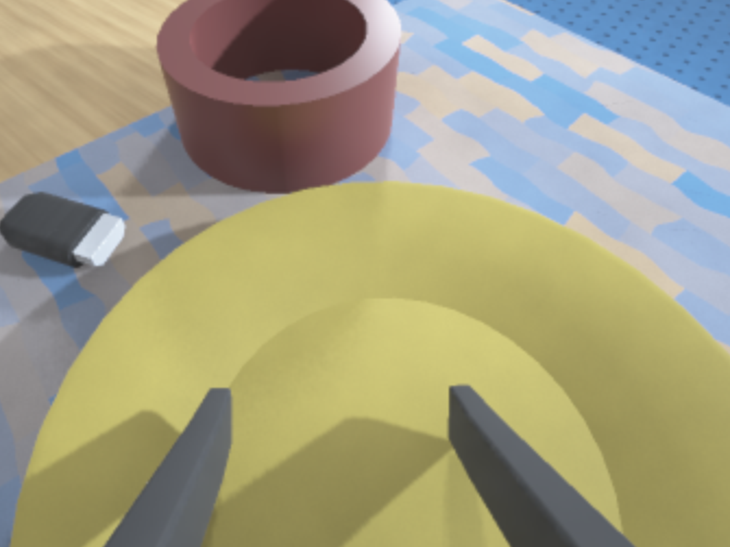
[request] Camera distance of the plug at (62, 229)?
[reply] 19.7 cm
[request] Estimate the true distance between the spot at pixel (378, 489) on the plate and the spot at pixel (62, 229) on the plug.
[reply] 14.4 cm
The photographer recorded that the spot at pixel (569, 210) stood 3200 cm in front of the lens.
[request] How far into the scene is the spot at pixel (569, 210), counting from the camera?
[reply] About 23.1 cm, going by the photo. Is 3200 cm a typo?
